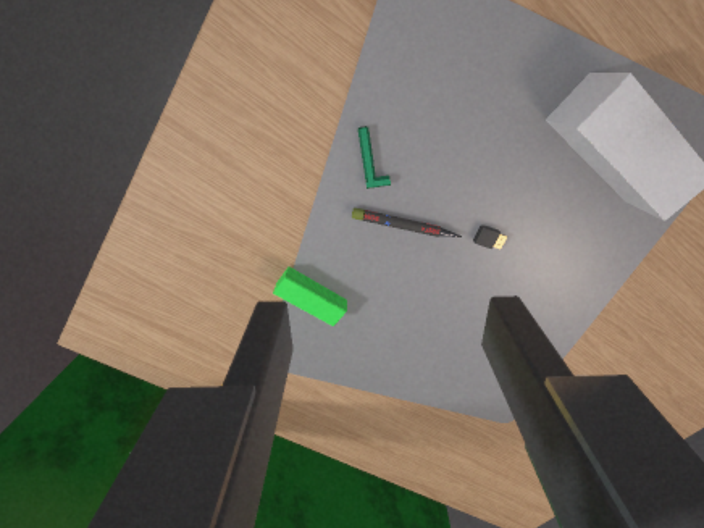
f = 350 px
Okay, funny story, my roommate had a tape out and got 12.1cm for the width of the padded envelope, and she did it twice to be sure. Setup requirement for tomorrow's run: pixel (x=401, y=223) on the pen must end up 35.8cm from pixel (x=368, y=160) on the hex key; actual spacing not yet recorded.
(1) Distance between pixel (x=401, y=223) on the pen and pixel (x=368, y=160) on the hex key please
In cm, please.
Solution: roughly 6.5cm
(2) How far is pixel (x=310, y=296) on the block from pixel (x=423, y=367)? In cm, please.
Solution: approx 17.4cm
